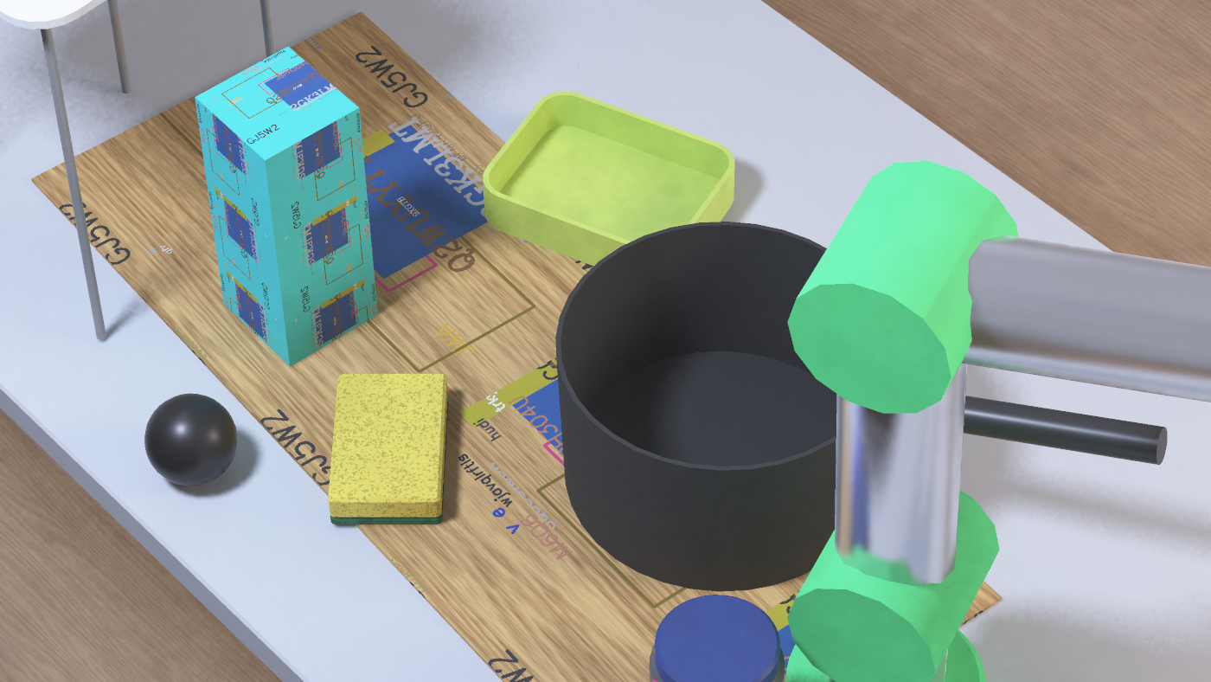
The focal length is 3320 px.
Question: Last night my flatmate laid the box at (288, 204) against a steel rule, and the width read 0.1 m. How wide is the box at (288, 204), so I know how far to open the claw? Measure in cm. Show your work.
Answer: Actual span = 10.0 cm, as given
So the width is 10.0 cm.
